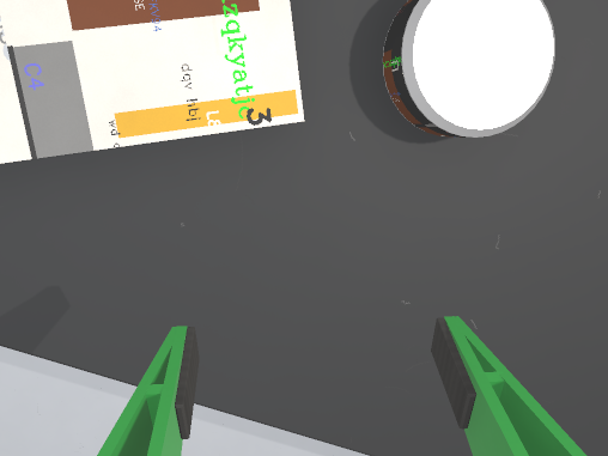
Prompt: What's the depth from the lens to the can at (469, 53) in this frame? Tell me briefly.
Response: Roughly 11 in from the viewpoint.

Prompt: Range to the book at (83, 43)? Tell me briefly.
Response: Maybe 10 in.

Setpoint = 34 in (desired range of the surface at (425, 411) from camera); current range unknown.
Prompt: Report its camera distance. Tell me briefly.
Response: The surface at (425, 411) sits about 14 in away.

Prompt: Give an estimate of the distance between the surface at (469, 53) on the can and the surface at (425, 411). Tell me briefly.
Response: Somewhere around 9 in.

